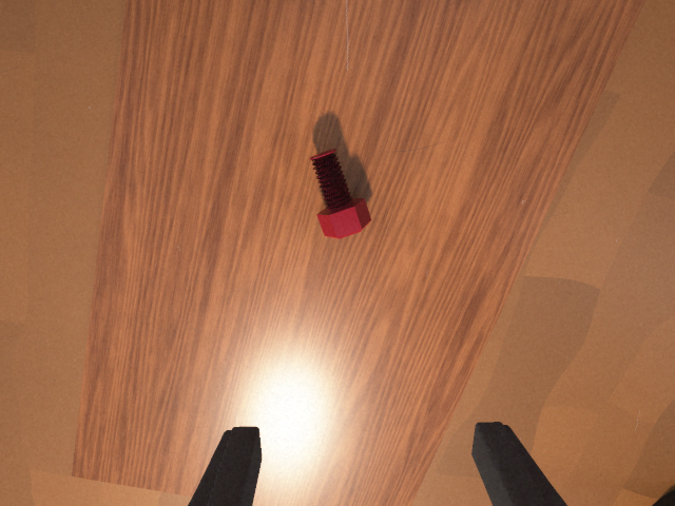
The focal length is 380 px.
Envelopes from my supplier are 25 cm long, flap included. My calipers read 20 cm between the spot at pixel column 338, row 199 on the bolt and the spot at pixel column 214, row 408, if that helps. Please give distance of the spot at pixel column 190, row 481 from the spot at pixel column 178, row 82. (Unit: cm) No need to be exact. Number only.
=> 32
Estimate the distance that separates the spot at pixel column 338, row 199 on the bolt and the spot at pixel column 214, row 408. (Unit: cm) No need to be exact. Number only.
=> 20
